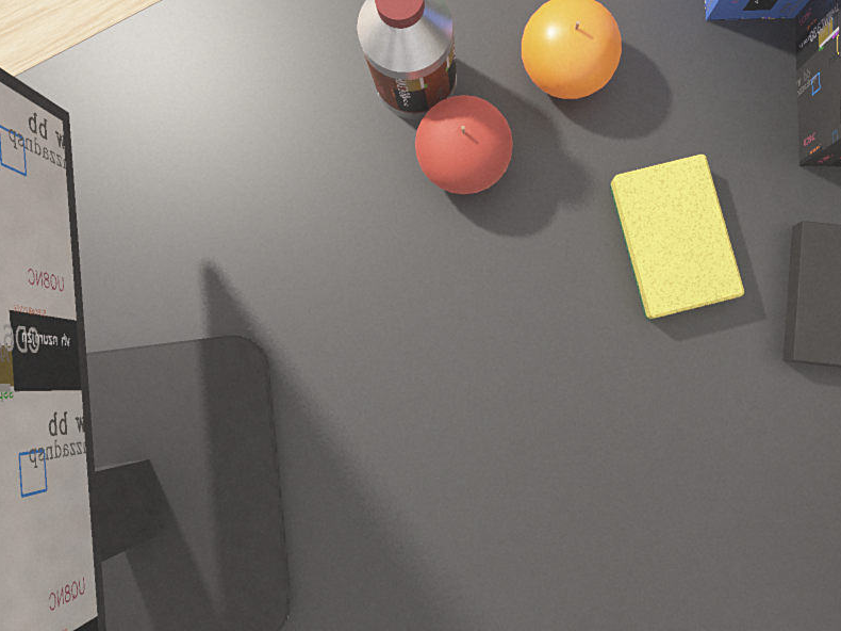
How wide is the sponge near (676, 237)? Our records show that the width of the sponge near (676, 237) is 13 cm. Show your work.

Actual span = 13.0 cm (from the question)
Answer: 13.0 cm
